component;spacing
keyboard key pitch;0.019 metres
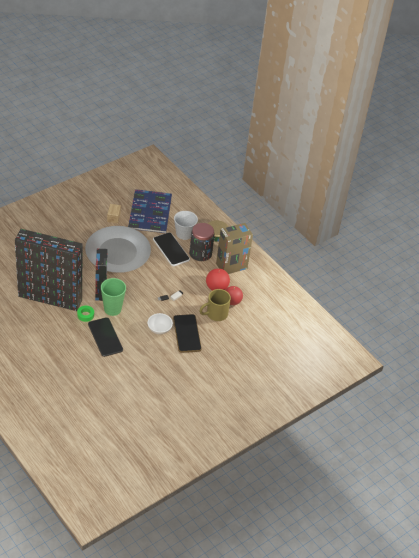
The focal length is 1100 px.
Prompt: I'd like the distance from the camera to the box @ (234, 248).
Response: roughly 3.82 metres

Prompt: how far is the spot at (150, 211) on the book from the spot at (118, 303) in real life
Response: roughly 0.53 metres

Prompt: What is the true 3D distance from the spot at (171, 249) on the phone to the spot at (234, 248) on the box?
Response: roughly 0.26 metres

